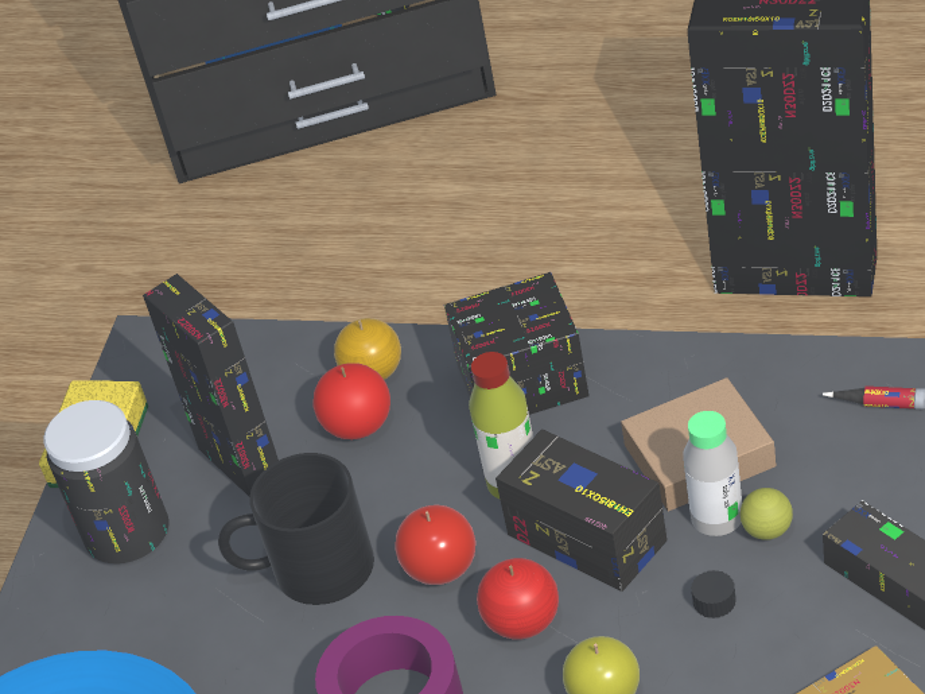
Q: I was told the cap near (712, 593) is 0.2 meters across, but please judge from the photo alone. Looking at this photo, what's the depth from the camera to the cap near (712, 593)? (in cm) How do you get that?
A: Physical size ≈ 3.4 cm
Opposite edges: (692, 596), (734, 591)
Size in pixels = sqrt((734 - 692)^2 + (596 - 591)^2) = 42 px
Focal length ≈ 2250 px
Distance = focal length * physical size / size in pixels = 2250 * 3.4 / 42 = 182.1 cm
